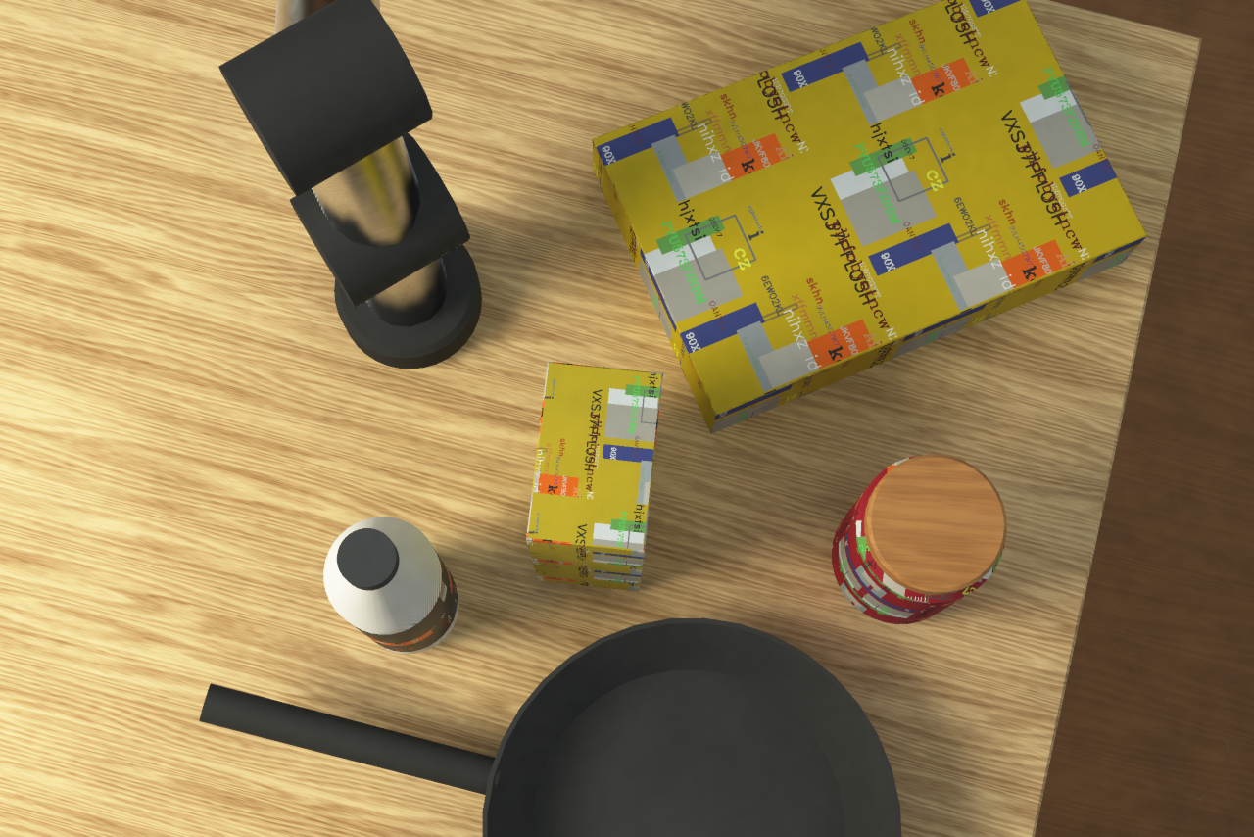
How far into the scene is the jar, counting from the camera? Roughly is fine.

Measured from the camera, the jar is 94 cm away.

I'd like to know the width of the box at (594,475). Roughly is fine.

The true width of the box at (594,475) is 6 cm.

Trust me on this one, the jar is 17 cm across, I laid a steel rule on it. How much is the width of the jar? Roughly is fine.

The span of the jar from edge to edge is 17 cm.

